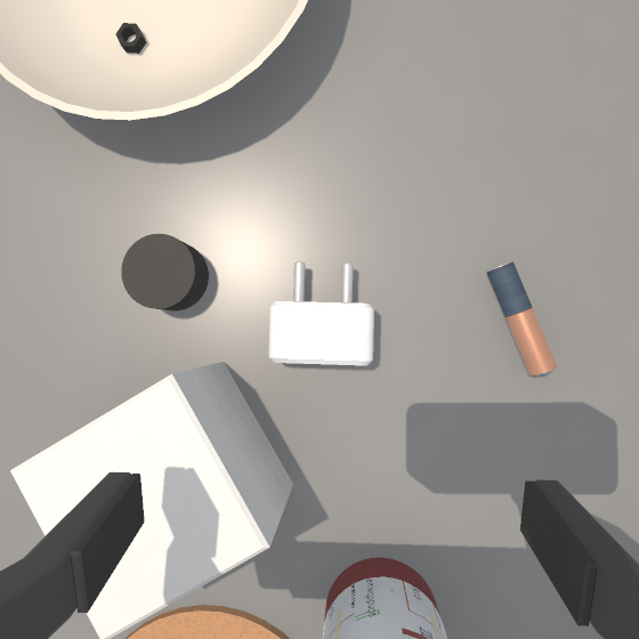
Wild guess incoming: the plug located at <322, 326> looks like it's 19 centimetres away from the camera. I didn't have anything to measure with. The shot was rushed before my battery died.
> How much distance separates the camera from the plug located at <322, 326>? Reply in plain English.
Maybe 17.3 centimetres.
